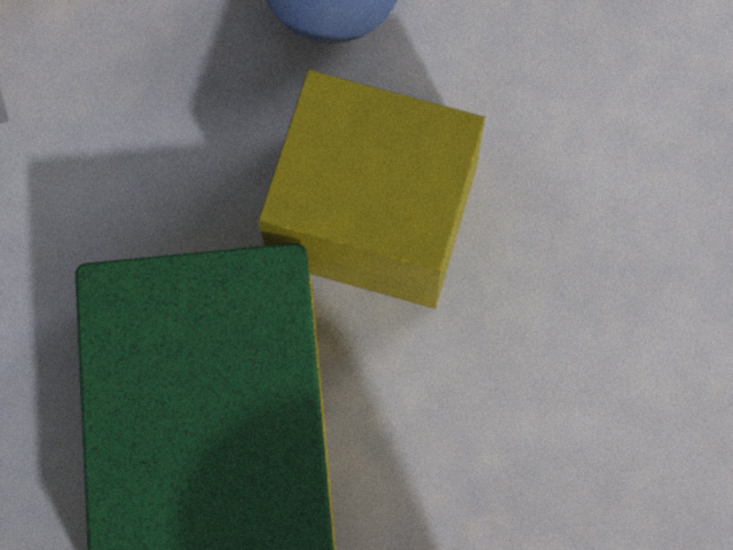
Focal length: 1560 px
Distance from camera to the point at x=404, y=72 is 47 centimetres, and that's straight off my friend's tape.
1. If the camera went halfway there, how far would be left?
23.5 centimetres
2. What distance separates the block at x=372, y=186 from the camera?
about 41.8 centimetres
